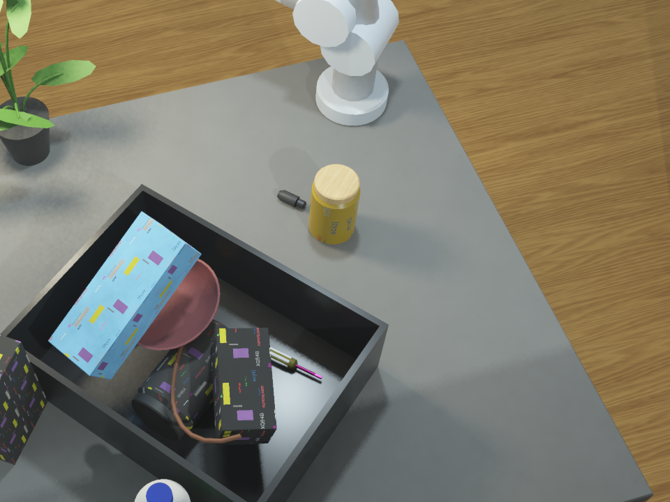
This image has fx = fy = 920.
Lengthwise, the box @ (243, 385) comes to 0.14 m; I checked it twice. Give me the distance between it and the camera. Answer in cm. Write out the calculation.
True size = 14.0 cm (as stated)
Edge pixels: (240, 328), (246, 443)
Apparent size = sqrt((246 - 240)**2 + (443 - 328)**2) = 115 px
Depth = focal length * true size / apparent size = 920 * 14.0 / 115 = 112.0 cm
